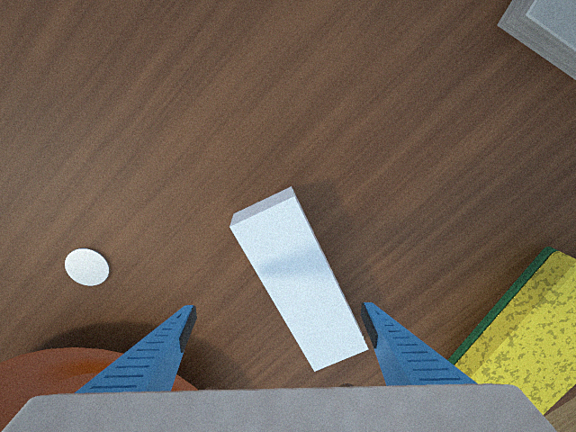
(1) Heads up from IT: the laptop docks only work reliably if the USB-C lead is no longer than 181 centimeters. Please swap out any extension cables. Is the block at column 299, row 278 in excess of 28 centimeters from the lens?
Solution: nope
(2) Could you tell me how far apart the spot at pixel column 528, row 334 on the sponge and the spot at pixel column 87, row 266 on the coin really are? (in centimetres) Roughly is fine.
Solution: 28
